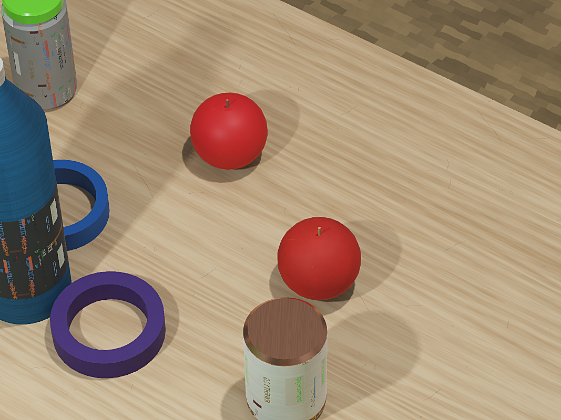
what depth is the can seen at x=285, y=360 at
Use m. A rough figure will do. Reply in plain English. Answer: The can seen at x=285, y=360 sits 1.7m from the camera.
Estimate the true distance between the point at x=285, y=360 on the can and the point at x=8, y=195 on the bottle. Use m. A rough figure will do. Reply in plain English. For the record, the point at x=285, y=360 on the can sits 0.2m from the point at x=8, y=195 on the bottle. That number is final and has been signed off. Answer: Taking depth into account, the point at x=285, y=360 on the can and the point at x=8, y=195 on the bottle are 0.2m apart.
